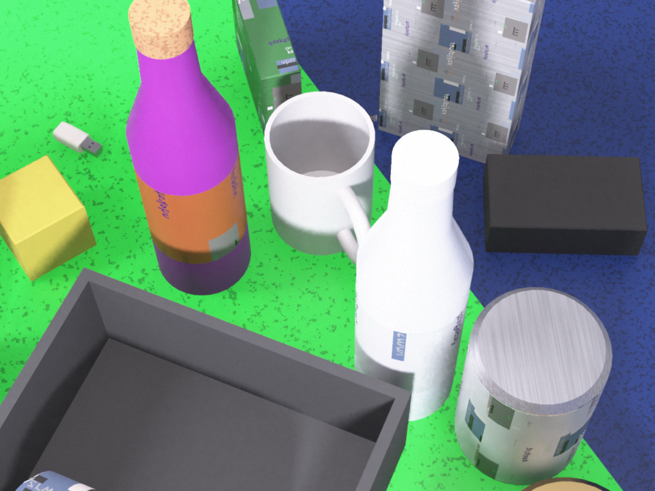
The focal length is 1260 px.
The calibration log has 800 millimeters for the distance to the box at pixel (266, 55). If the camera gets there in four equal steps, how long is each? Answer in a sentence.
That comes to 200 millimeters.
